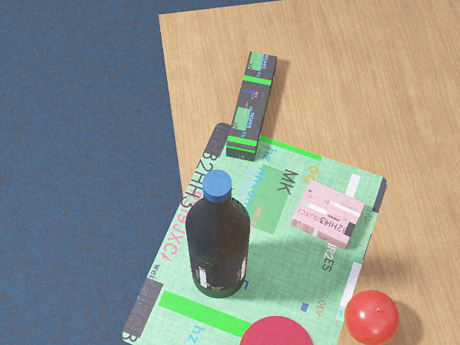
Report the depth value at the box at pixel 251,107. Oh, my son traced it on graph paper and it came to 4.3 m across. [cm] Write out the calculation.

4.3 m can't be right, so I'll go by the picture.
Physical size ≈ 4.5 cm
Edge pixels: (236, 102), (265, 109)
Size in pixels = √((265 − 236)² + (109 − 102)²) = 30 px
Focal length ≈ 690 px
Distance = focal length × physical size / size in pixels = 690 × 4.5 / 30 = 103.5 cm
